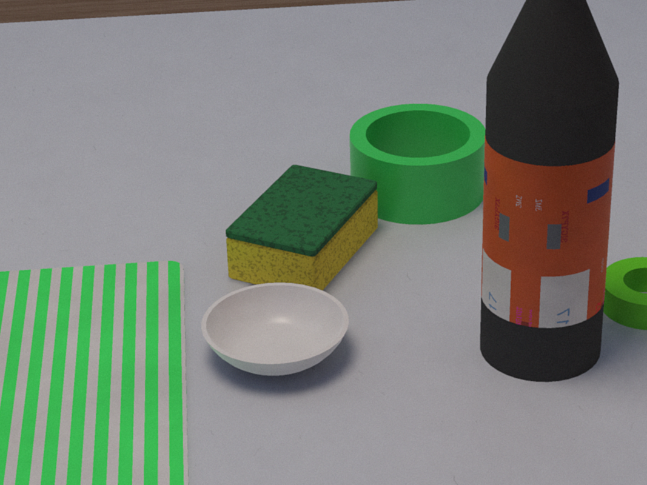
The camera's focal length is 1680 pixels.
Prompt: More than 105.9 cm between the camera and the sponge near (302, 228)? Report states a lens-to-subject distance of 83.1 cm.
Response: nope

